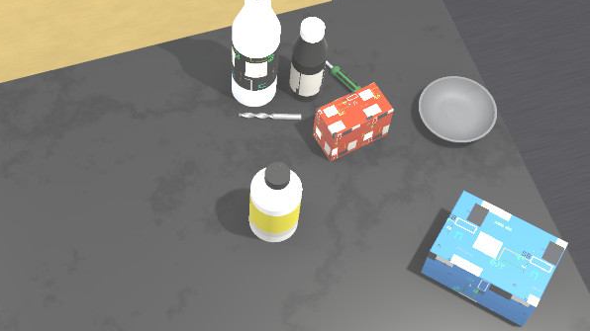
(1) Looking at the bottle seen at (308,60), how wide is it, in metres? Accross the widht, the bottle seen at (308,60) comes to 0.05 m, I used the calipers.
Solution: 0.05
